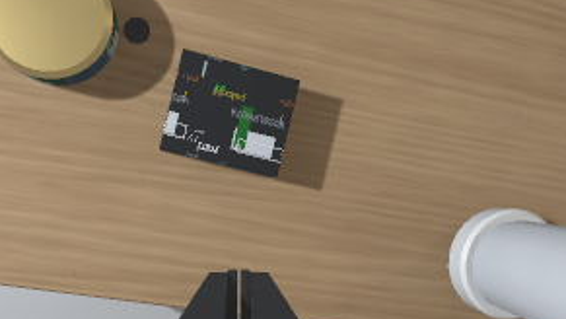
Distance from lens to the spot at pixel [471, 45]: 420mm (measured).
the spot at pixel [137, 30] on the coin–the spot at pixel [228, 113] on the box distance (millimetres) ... 97
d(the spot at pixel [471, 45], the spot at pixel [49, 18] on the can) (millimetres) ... 326
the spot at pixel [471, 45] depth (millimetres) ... 420
